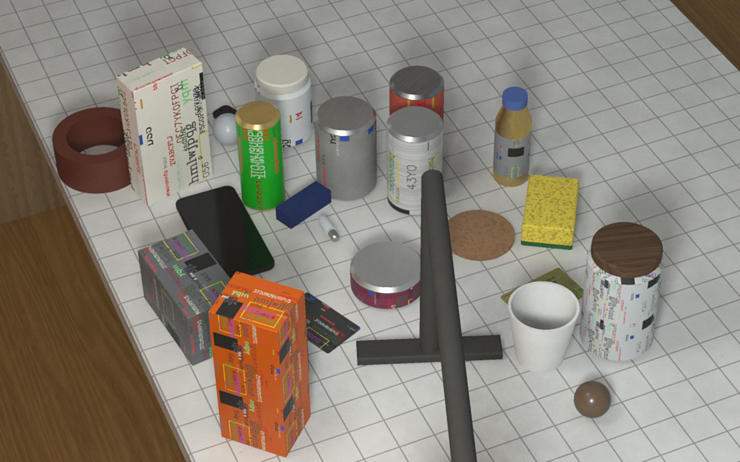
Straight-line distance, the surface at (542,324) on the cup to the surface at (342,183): 1 ft.
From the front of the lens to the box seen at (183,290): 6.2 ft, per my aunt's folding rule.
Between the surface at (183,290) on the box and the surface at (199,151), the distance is 0.9 ft.
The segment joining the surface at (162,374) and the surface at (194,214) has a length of 0.8 ft.
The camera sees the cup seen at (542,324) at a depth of 6.3 ft.
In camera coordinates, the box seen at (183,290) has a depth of 6.2 ft.
